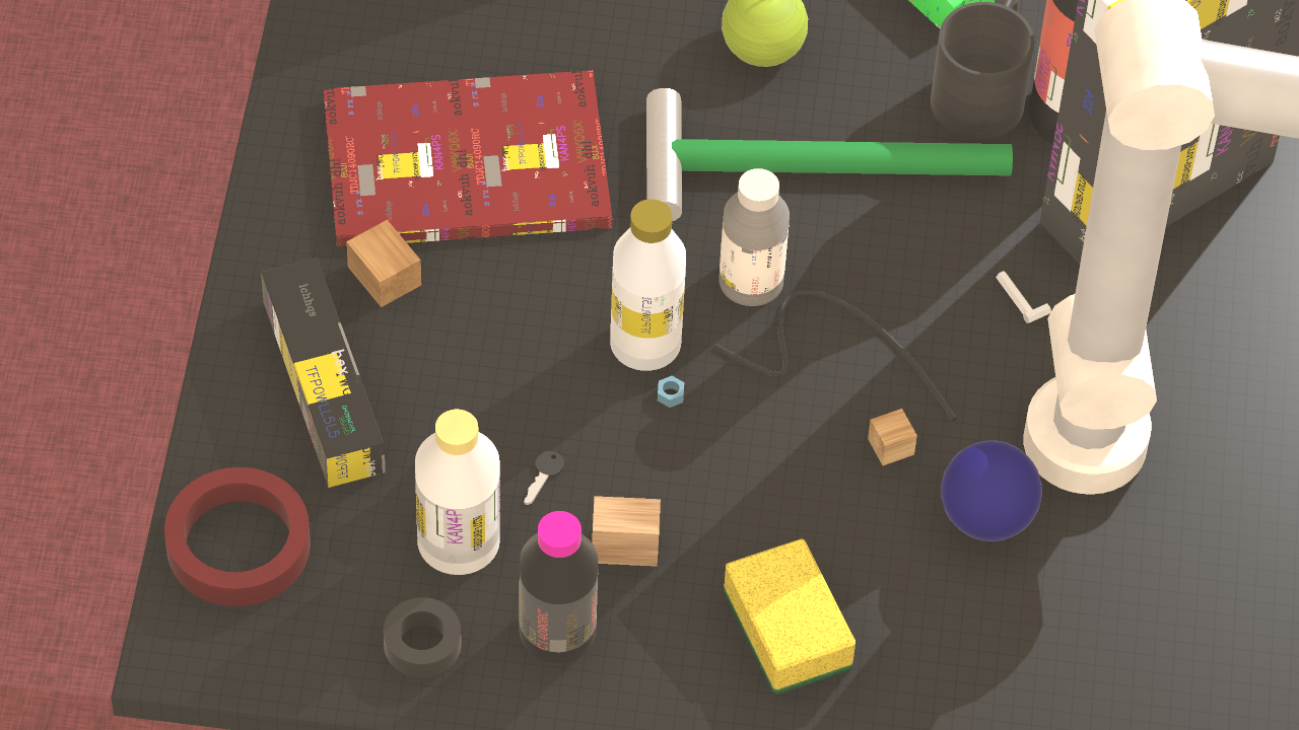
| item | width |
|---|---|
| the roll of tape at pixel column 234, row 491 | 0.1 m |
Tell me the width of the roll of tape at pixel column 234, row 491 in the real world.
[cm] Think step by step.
Actual size: about 10.0 cm (from the question)
There's nothing to calculate: the width is 10.0 cm.
